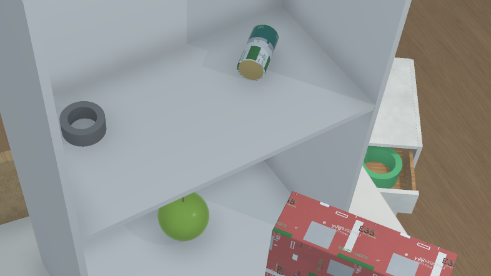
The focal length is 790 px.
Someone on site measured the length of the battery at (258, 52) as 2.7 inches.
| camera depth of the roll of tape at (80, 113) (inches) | 34.1 |
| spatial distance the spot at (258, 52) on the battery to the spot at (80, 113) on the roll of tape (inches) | 8.3 |
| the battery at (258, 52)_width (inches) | 1.2 |
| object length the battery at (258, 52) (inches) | 2.7 |
